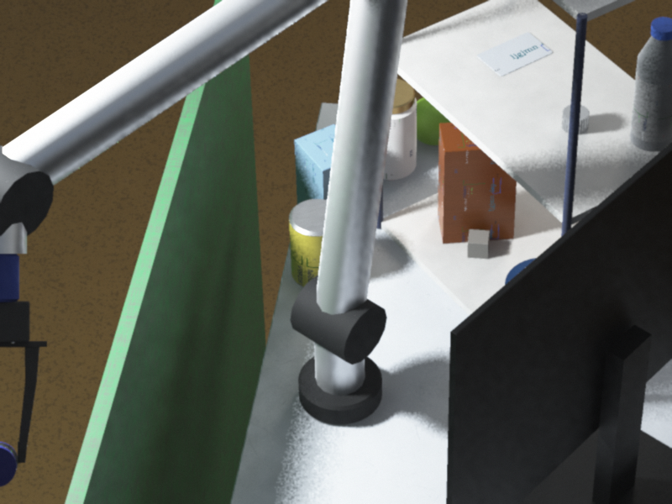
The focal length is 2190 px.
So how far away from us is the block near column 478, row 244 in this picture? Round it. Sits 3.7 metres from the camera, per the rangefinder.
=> 3.7 metres
